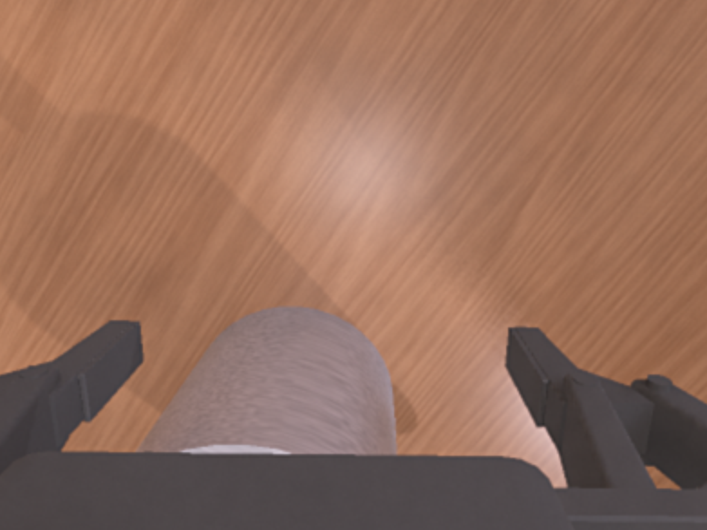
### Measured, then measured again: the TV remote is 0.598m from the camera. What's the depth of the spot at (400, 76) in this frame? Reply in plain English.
0.172m or so.

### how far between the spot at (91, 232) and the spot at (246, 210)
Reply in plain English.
Around 0.058m.

